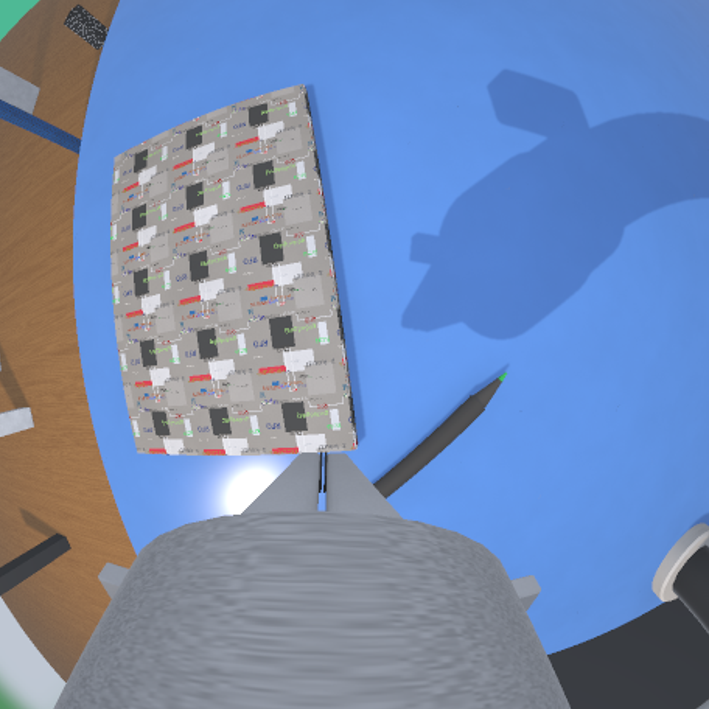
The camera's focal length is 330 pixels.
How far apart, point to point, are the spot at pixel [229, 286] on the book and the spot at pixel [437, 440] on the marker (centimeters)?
approx 15.4 cm
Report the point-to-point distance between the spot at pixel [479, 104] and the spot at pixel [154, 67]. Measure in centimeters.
Roughly 29.1 cm.
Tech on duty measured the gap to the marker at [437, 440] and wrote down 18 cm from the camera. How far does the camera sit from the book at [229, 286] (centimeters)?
That's 18.5 cm.
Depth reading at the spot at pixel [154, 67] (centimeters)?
It's 18.5 cm away.
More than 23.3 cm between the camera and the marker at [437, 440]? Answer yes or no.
No.
